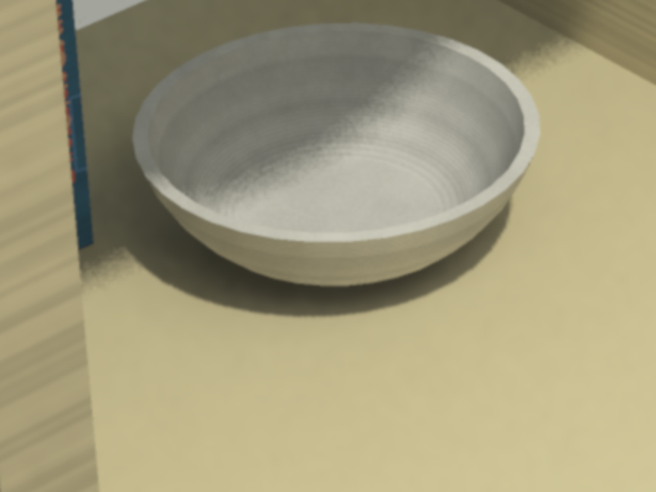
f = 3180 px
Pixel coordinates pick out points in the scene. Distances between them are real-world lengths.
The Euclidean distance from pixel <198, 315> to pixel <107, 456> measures 46 millimeters.
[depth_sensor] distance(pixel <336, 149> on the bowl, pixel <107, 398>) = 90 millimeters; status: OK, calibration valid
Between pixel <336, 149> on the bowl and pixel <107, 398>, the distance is 90 millimeters.
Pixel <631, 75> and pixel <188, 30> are 102 millimeters apart.
